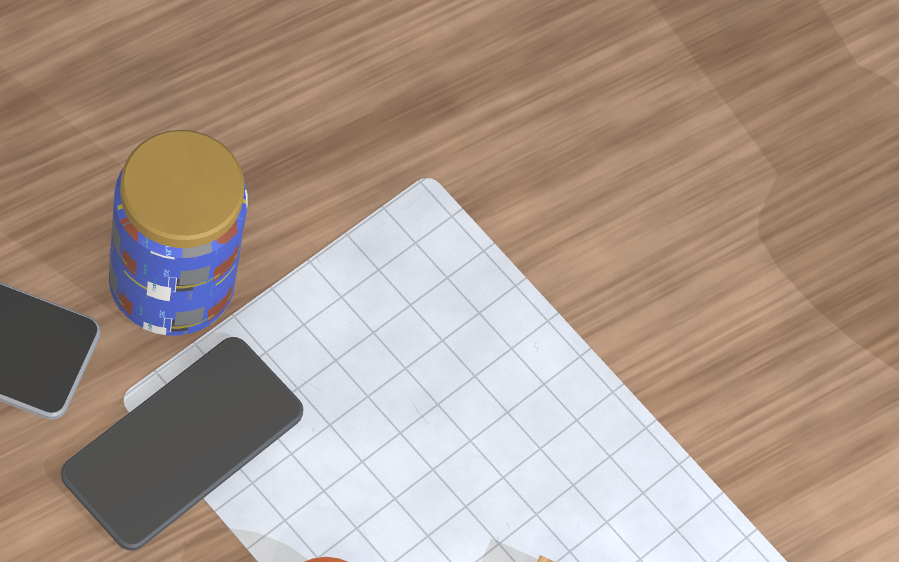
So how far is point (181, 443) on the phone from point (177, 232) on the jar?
That's roughly 15 centimetres.
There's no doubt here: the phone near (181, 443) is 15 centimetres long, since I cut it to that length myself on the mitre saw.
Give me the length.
No need to estimate: it's 15 centimetres.
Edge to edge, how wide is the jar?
8 centimetres wide.
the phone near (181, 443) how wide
7 centimetres
